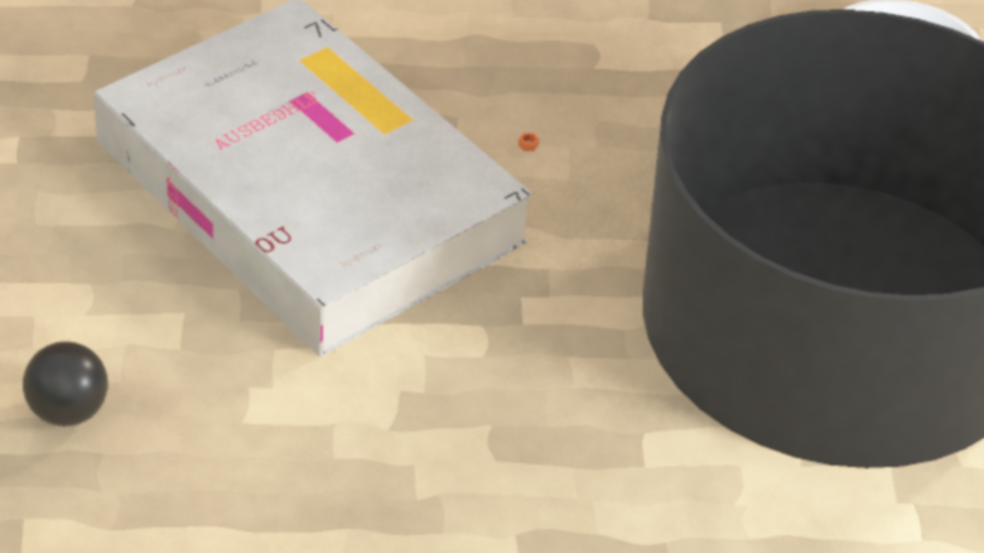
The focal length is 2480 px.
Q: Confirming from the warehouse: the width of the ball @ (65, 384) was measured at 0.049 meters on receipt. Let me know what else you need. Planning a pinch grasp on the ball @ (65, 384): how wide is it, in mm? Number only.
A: 49
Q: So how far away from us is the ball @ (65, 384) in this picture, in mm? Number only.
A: 1449
